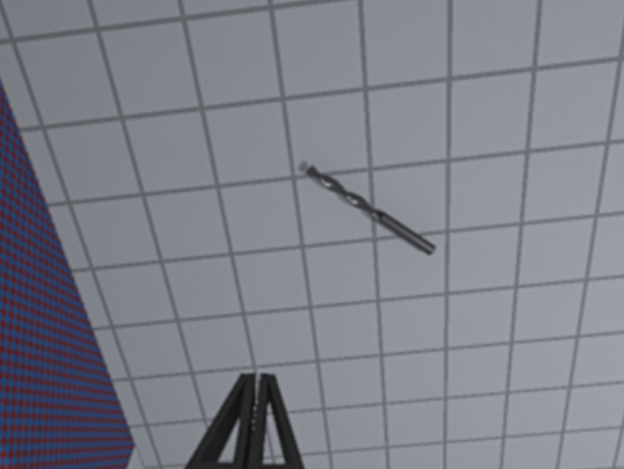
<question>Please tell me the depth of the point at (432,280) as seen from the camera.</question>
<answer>The z-distance from the camera to the point at (432,280) is 38.1cm.</answer>
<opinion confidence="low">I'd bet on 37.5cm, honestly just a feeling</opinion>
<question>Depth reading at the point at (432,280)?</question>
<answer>In camera coordinates, the point at (432,280) has a depth of 38.1cm.</answer>
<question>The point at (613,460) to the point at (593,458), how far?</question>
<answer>The vector from the point at (613,460) to the point at (593,458) has a length of 1.7cm.</answer>
